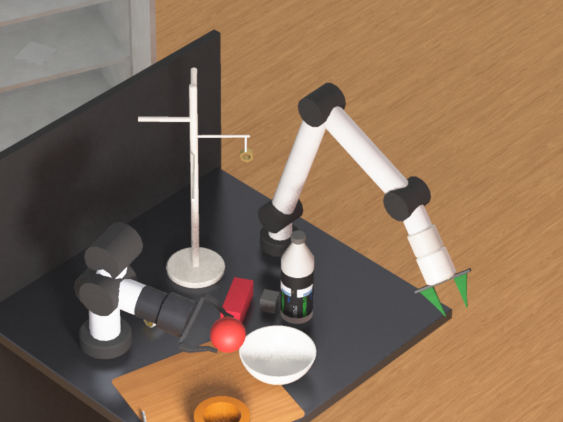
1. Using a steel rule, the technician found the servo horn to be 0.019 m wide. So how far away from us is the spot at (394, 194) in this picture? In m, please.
About 4.85 m
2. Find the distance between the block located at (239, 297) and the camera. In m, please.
About 5 m
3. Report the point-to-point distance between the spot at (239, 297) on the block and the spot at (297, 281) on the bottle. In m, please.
About 0.15 m
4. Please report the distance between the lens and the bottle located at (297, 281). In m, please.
About 4.93 m
